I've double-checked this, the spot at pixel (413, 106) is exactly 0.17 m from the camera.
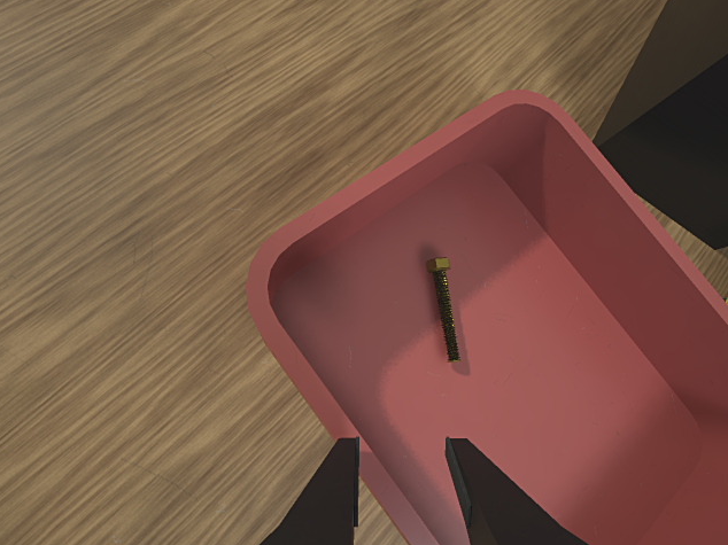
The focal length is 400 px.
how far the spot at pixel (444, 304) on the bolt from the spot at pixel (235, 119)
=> 0.1 m
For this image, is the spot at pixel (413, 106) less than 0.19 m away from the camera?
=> Yep
